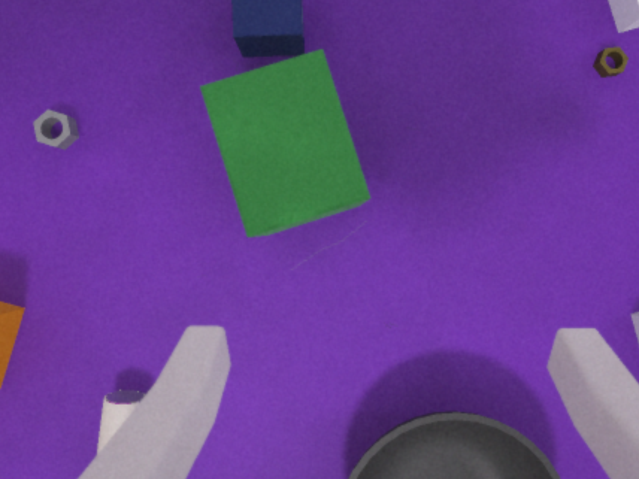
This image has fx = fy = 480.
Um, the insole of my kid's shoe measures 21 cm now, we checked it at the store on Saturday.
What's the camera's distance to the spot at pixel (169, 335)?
24 cm
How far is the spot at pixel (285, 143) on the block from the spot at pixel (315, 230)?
7 cm
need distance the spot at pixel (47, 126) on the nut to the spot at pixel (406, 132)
18 cm
